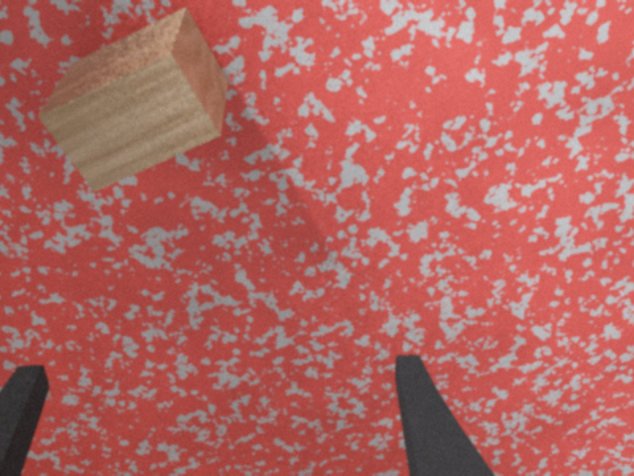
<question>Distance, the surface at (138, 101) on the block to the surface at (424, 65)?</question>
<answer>I'd say 13.5 cm.</answer>
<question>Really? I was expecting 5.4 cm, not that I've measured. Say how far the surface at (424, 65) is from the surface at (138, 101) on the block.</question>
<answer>About 13.5 cm apart.</answer>
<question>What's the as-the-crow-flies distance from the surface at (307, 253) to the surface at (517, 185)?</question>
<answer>Close to 11.6 cm.</answer>
